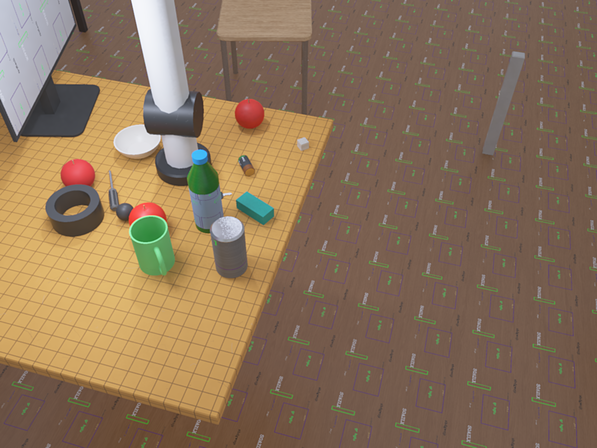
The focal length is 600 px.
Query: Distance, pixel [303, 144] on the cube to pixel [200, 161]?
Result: 37.1 cm.
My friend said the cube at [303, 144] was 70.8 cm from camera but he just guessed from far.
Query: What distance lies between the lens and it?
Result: 146.5 cm.
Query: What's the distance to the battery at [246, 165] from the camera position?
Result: 140.4 cm.
